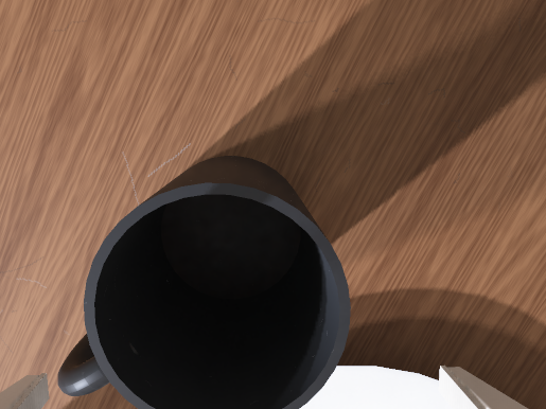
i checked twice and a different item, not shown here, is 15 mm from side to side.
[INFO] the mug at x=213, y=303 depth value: 239 mm
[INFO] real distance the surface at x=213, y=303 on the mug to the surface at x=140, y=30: 131 mm
